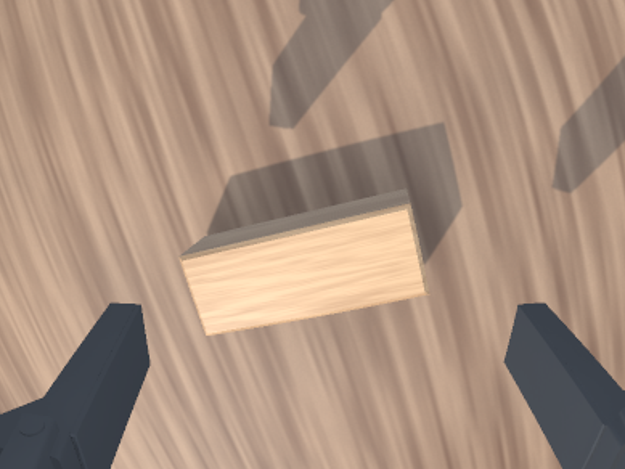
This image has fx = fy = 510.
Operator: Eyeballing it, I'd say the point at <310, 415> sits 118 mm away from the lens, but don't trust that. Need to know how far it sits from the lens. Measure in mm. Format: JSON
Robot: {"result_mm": 184}
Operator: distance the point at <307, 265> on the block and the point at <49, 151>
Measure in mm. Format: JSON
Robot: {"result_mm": 110}
